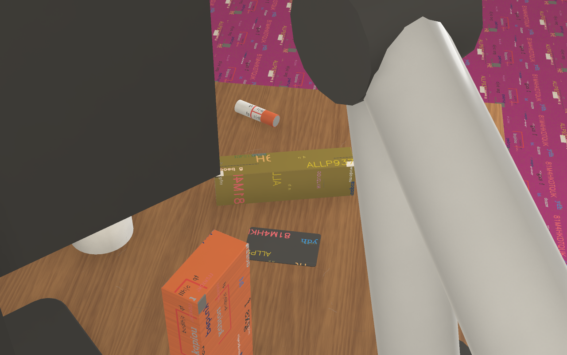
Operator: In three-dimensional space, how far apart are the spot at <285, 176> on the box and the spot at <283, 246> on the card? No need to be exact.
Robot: 9 centimetres
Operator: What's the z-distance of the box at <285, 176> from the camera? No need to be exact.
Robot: 105 centimetres
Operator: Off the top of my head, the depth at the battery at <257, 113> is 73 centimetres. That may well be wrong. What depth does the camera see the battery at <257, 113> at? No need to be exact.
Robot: 119 centimetres
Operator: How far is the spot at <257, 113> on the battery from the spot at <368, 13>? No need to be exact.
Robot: 70 centimetres
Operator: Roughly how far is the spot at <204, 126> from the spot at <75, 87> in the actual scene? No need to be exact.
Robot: 15 centimetres
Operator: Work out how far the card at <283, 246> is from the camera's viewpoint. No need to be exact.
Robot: 101 centimetres
